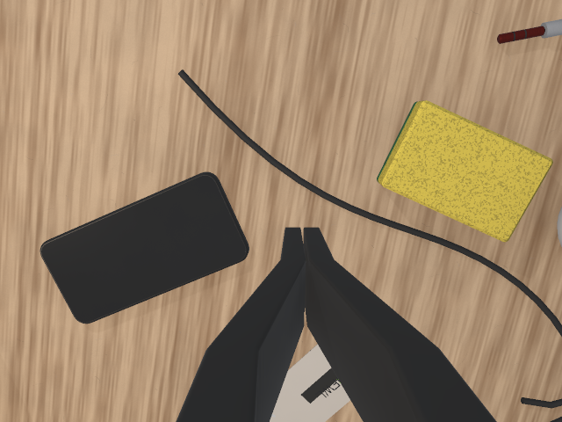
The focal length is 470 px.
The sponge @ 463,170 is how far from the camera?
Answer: Its depth is about 315 mm.
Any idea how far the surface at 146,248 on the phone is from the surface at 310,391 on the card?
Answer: 176 mm or so.
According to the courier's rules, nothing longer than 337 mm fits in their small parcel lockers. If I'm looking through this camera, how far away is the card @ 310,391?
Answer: It's 381 mm away.
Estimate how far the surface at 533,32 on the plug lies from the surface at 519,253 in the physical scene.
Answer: roughly 157 mm
